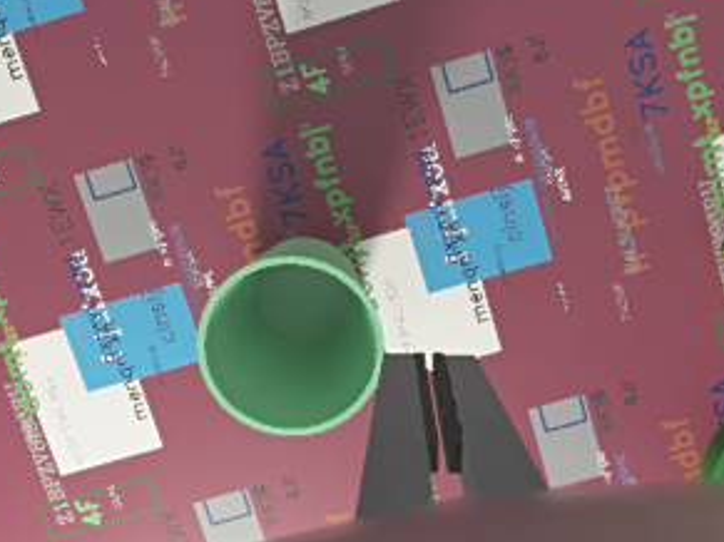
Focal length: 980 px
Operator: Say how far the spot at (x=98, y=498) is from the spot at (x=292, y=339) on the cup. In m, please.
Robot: ~0.139m.
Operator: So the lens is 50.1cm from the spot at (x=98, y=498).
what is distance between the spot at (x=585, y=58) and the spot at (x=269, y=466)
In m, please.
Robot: ~0.251m.
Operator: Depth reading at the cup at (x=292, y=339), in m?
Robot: ~0.473m.
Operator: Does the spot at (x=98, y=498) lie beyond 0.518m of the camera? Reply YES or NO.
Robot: NO.
